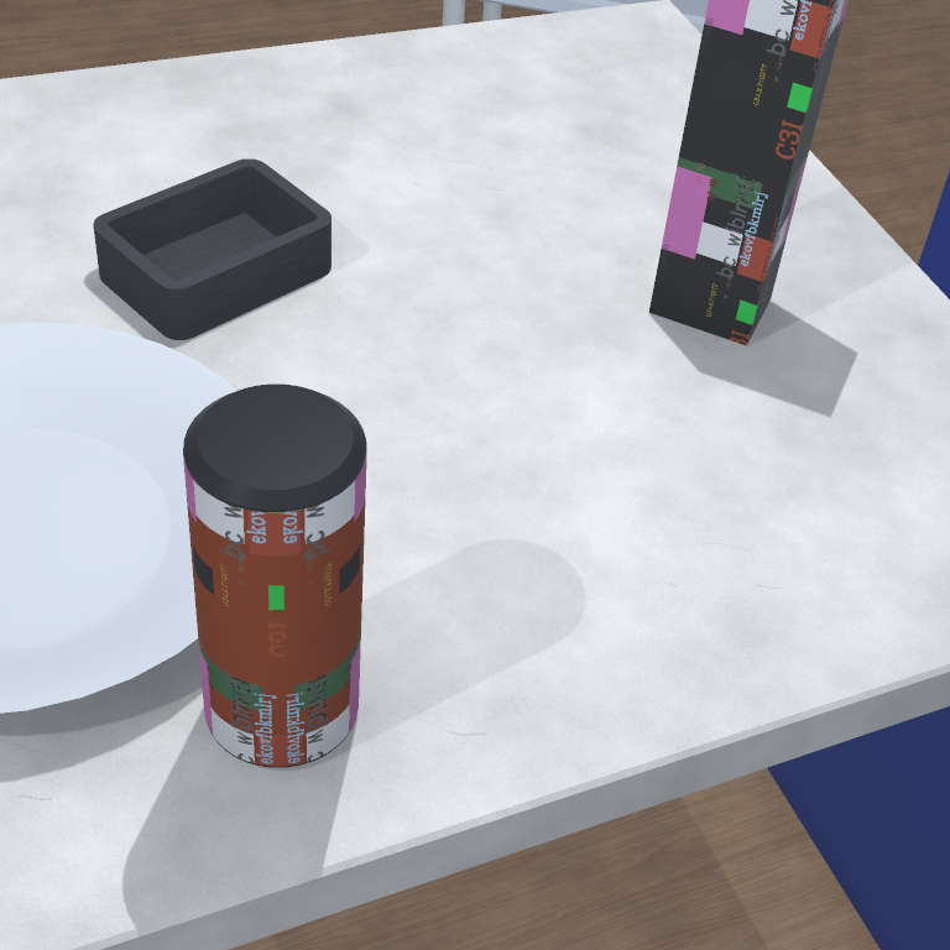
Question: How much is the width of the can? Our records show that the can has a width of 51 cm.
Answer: 51 cm can't be right. It looks like about 51 millimetres.

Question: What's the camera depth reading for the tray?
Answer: 730 millimetres

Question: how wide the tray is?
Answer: 100 millimetres

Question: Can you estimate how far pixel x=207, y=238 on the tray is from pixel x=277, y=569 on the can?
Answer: 318 millimetres

